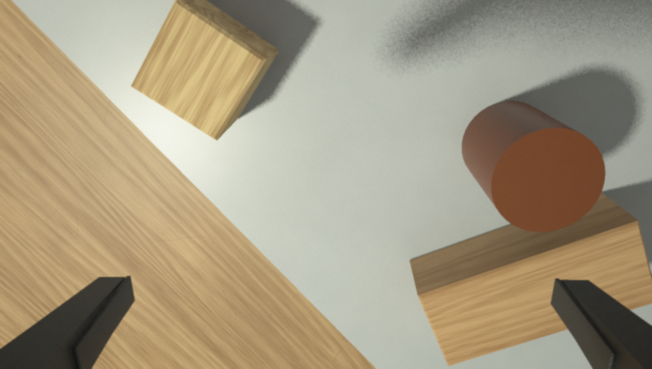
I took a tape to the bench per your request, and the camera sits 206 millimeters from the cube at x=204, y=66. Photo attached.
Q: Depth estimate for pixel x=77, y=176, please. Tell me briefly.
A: Depth: 276 millimeters.
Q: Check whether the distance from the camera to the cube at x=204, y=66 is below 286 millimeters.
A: yes
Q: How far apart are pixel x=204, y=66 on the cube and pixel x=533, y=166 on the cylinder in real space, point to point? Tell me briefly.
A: It comes to 143 millimeters.
